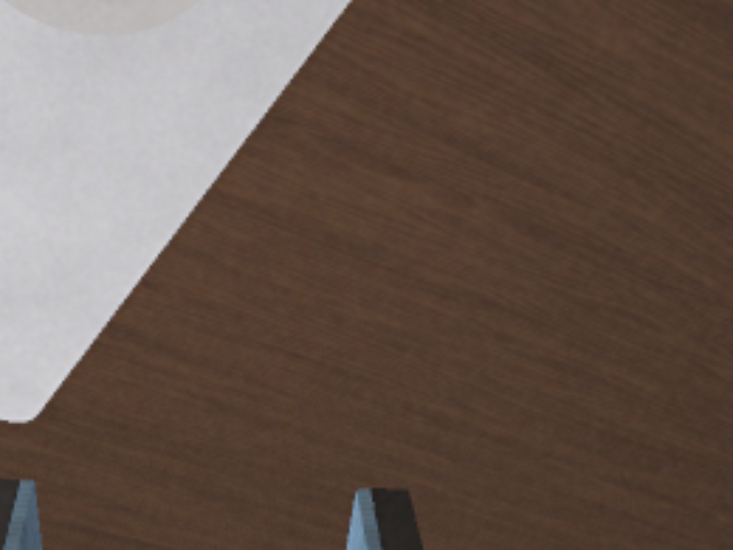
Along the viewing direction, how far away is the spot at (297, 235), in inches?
62.8 inches
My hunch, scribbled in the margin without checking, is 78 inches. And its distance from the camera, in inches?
62.8 inches
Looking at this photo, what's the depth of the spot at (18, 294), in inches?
16.8 inches
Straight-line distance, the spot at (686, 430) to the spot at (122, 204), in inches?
74.4 inches
